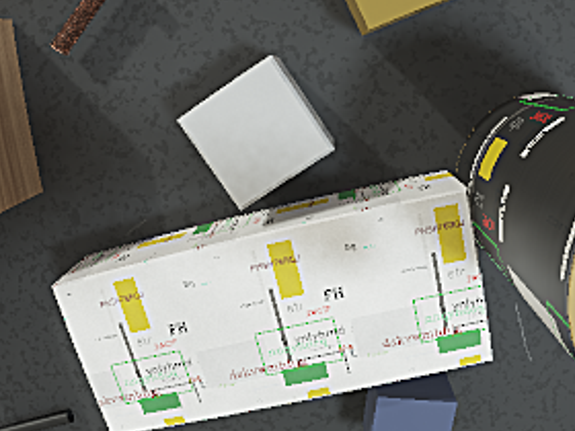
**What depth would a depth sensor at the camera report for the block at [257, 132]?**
About 191 millimeters from the camera.

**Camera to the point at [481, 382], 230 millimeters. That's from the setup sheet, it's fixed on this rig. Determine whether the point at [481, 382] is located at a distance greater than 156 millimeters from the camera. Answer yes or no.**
Yes

